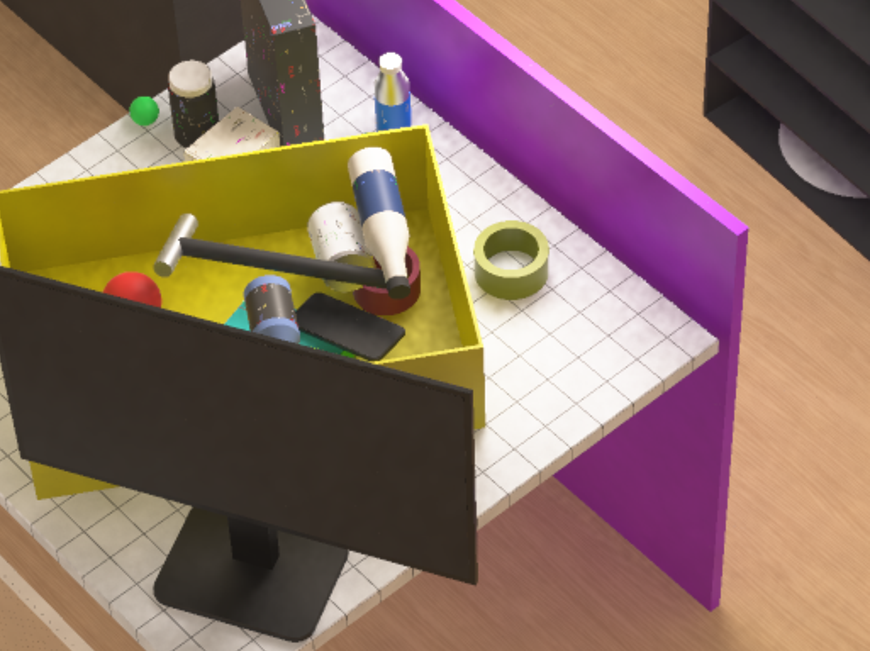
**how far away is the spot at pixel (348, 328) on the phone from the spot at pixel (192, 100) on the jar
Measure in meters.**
Looks like 0.46m.

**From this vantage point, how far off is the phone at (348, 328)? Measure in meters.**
Close to 4.2m.

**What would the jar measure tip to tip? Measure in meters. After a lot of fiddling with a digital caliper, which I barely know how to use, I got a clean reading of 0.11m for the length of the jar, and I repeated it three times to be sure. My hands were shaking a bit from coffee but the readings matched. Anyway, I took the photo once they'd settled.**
0.11m end to end.

